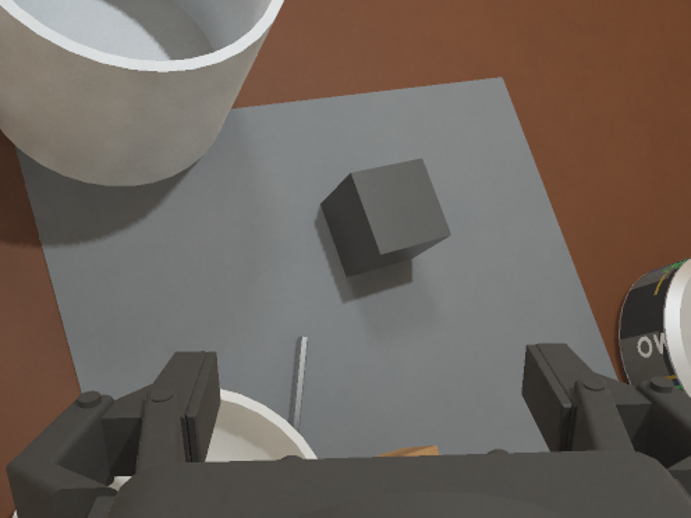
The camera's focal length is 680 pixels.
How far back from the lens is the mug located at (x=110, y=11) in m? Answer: 0.258m
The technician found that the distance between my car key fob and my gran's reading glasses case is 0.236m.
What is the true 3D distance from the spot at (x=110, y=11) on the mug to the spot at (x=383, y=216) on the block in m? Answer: 0.128m
